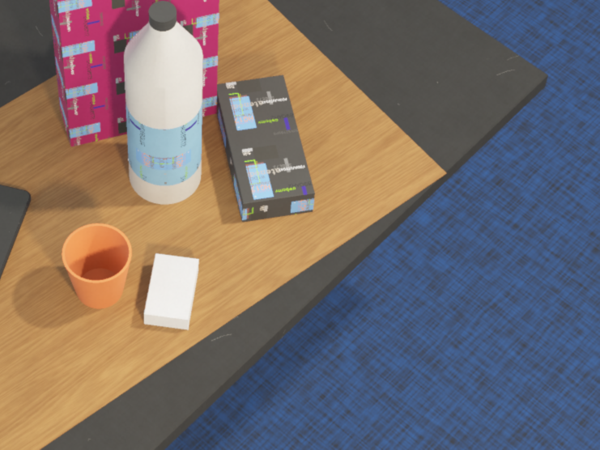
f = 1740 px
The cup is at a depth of 203 centimetres.
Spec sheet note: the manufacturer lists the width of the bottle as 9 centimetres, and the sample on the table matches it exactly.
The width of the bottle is 9 centimetres.
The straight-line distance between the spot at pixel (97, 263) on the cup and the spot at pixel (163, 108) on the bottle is 23 centimetres.
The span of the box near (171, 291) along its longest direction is 9 centimetres.
